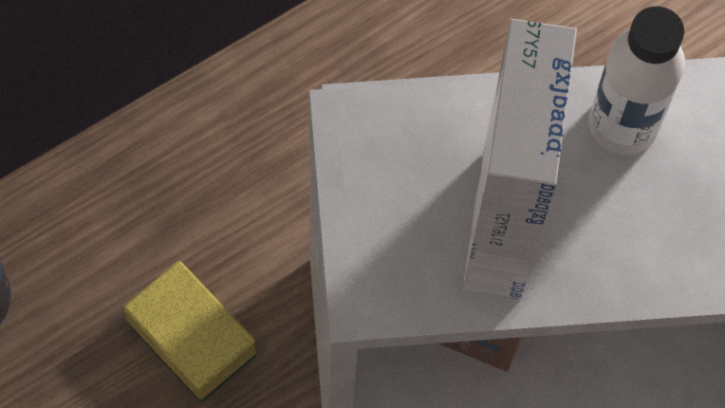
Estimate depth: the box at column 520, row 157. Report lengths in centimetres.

98.2 cm

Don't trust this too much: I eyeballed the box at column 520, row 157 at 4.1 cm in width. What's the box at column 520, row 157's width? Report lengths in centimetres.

3.9 cm

